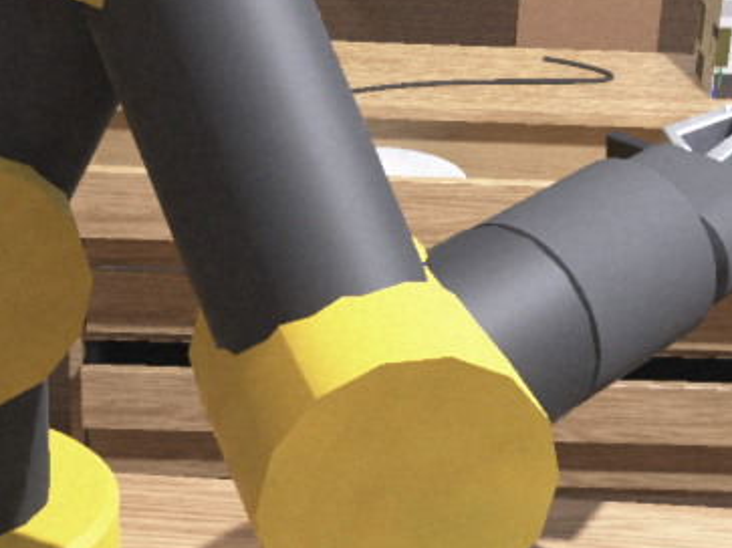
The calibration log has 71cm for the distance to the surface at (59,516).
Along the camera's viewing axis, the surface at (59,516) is 71cm out.
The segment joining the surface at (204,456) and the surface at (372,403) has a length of 150cm.
